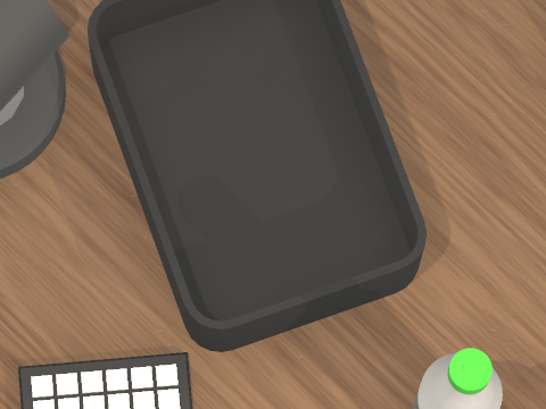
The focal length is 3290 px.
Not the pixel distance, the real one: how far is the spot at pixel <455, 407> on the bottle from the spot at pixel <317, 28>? about 1.3 feet
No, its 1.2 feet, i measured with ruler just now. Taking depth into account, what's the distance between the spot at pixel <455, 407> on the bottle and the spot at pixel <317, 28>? 1.2 feet
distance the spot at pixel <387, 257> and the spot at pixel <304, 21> about 0.6 feet
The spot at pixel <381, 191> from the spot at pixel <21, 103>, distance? about 0.9 feet
